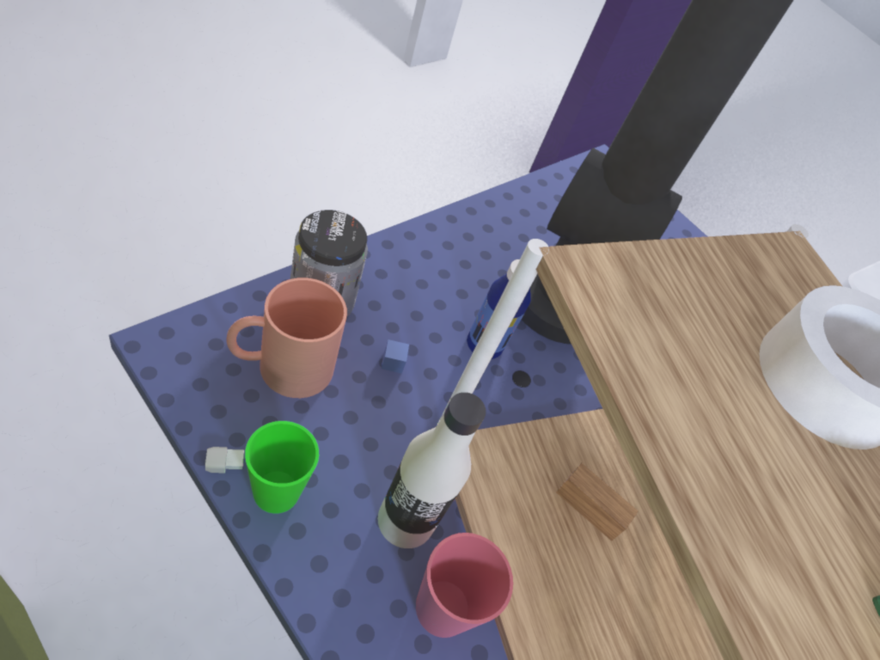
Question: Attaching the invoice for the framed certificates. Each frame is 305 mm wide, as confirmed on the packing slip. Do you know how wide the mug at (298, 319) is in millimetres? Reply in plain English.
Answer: Measured across, the mug at (298, 319) comes to 124 mm.

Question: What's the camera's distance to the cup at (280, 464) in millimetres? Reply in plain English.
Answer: The camera sees the cup at (280, 464) at a depth of 707 mm.

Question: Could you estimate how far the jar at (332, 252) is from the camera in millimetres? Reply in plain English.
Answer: The distance from the camera to the jar at (332, 252) is 755 mm.

